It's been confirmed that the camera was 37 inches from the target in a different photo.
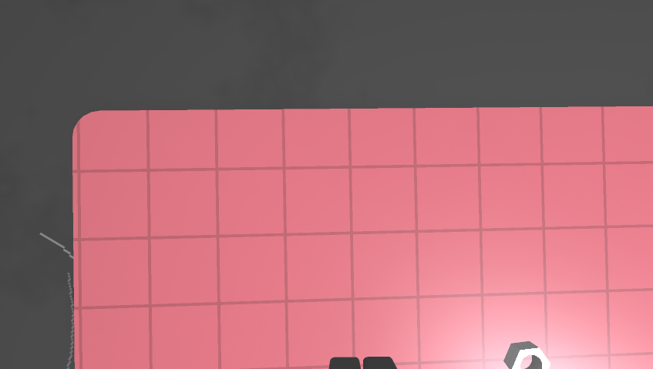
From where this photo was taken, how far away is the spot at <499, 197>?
6 inches

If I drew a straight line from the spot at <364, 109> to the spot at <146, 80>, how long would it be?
3 inches

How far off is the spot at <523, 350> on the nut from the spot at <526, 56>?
4 inches

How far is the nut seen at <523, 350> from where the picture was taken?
6 inches

